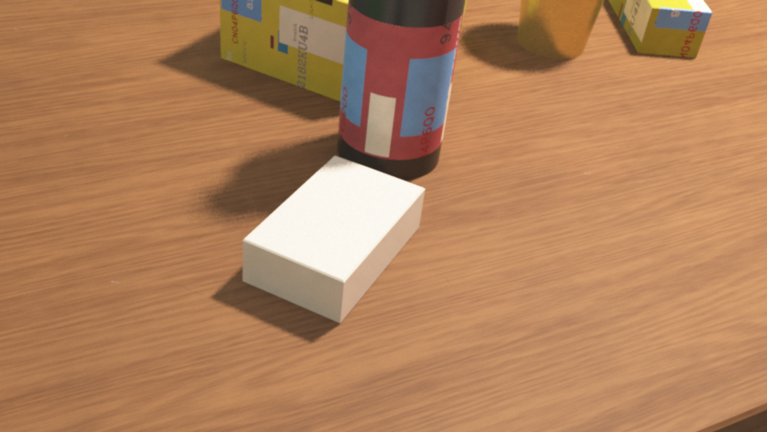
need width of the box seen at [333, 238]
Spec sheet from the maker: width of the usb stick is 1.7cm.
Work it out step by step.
Depth ≈ 42.6 cm
Edges: (288, 197), (380, 273)
Apparent size = √((380 - 288)² + (273 - 197)²) = 119 px
Focal length ≈ 850 px
True size = depth × apparent size / focal length = 42.6 × 119 / 850 = 6.0 cm
